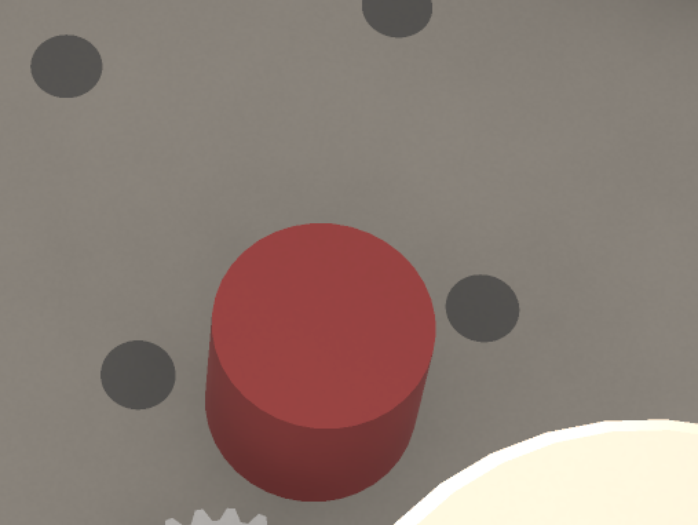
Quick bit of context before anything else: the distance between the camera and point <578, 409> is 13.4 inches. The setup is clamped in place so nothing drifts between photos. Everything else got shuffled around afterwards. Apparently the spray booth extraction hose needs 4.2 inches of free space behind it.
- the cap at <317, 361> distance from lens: 12.5 inches
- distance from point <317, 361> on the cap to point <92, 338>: 1.3 inches
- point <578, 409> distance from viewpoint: 13.4 inches
